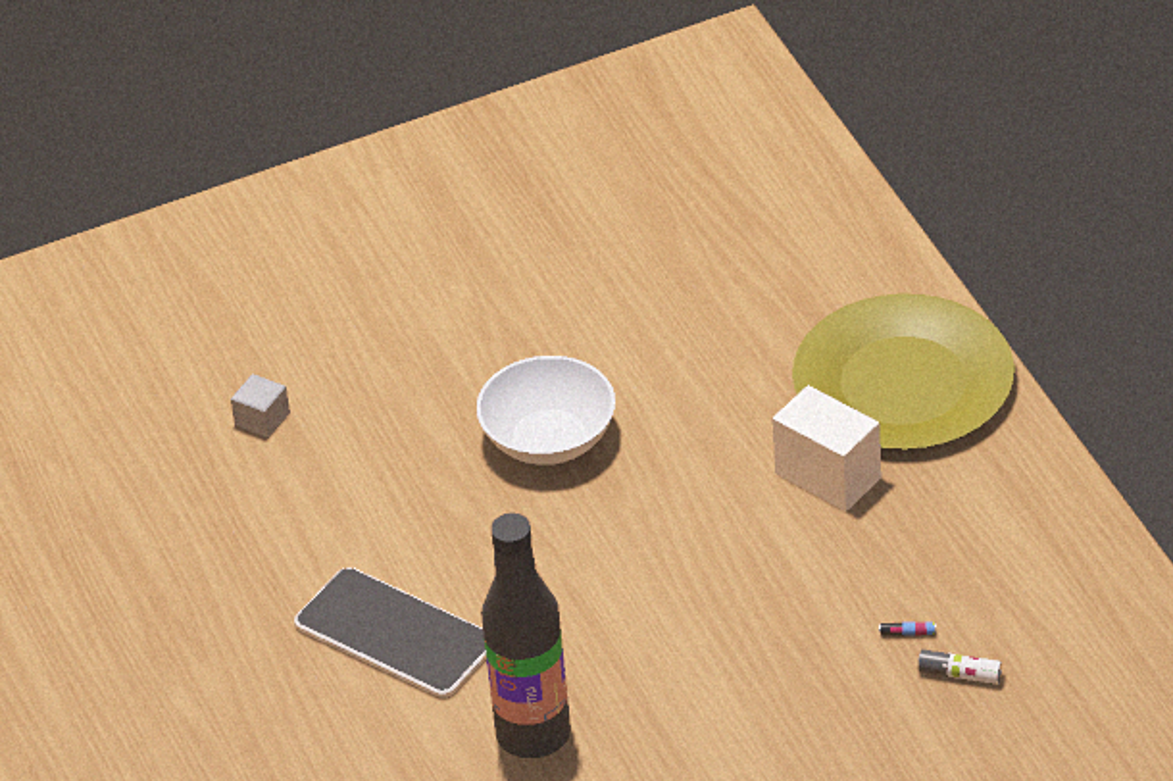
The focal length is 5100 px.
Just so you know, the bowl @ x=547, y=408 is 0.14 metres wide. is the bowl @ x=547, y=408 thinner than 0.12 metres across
no
